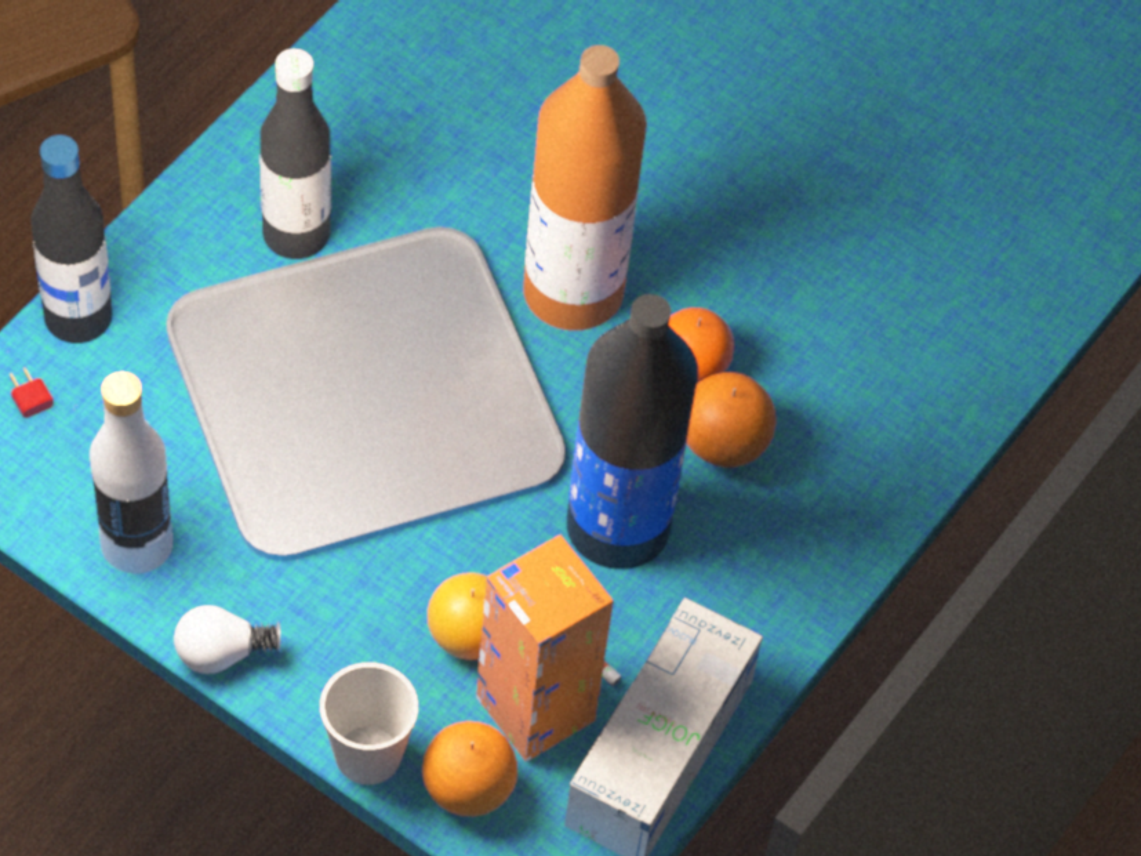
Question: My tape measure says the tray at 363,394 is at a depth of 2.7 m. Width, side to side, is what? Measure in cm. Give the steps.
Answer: Depth = 270.0 cm (given)
Edges: (204, 436), (521, 346)
Size in the image = √((521 - 204)² + (436 - 346)²) = 330 px
Focal length ≈ 3210 px
Physical size = depth × size in the image / focal length = 270.0 × 330 / 3210 = 27.8 cm
